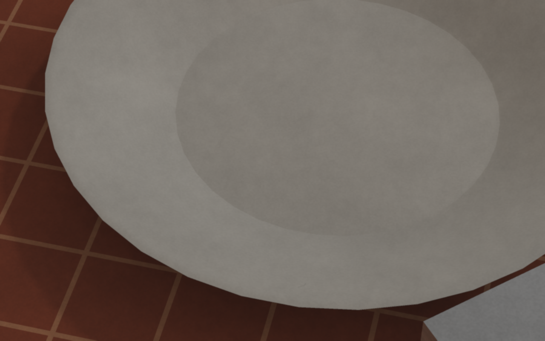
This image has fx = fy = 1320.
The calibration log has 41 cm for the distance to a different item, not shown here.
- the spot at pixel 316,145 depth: 45 cm
